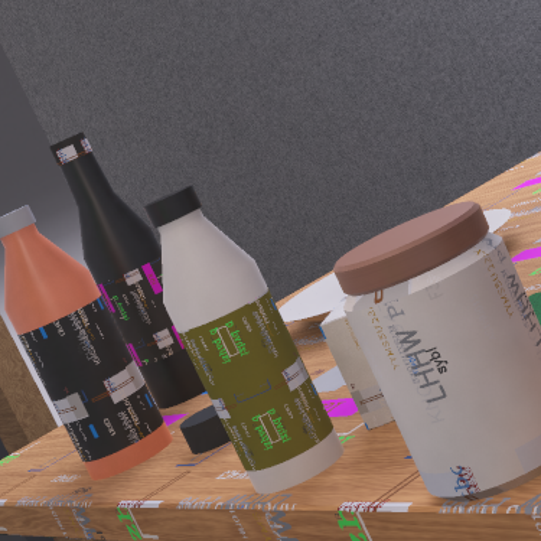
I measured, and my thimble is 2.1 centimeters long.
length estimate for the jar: 13.1 centimeters
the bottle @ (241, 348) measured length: 17.4 centimeters
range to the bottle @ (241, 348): 80.2 centimeters
